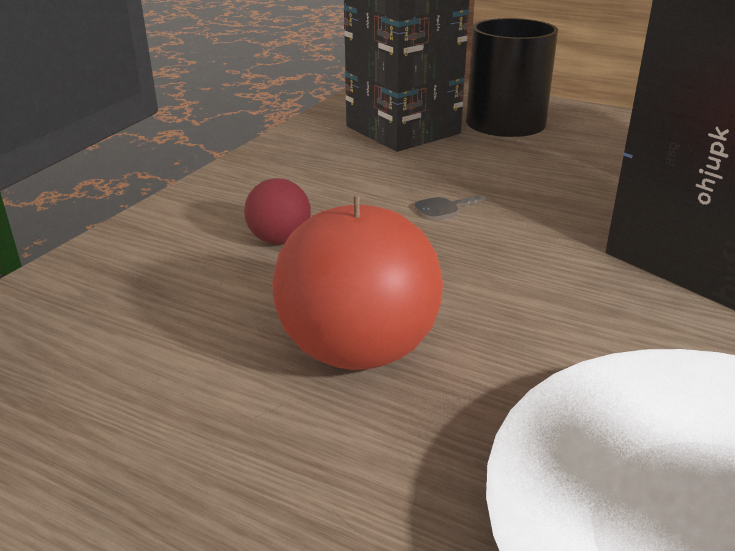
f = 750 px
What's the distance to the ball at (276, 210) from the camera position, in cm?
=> 43 centimeters
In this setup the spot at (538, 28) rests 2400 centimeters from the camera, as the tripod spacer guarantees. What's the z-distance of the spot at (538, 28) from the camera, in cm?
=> 2400 centimeters can't be right. It looks like about 61.3 centimeters.
